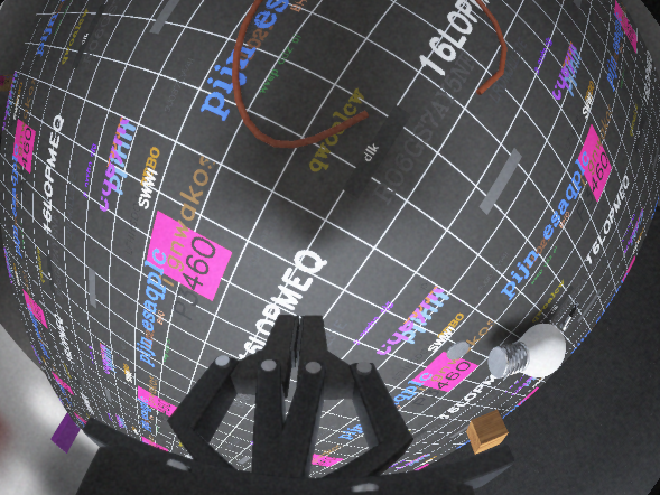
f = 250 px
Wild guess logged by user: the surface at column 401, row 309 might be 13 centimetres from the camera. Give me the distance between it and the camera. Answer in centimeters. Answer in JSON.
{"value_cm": 15.3}

